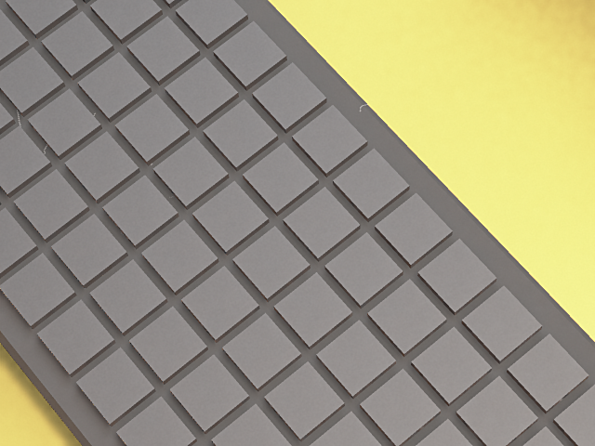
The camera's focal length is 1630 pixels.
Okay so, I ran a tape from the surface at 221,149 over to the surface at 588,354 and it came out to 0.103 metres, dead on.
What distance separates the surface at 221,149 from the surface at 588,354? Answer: 0.103 metres.
